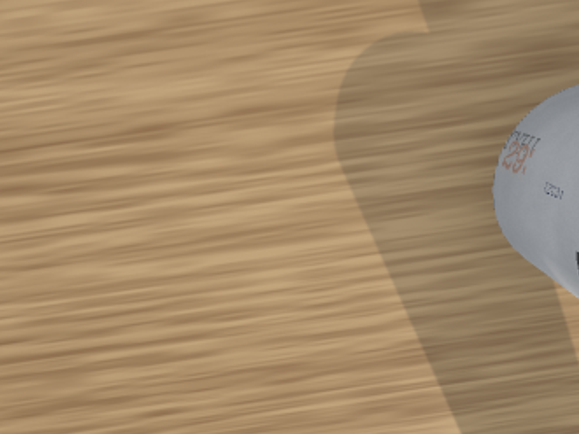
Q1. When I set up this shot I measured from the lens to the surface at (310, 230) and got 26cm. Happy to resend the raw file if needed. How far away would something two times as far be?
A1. 52cm

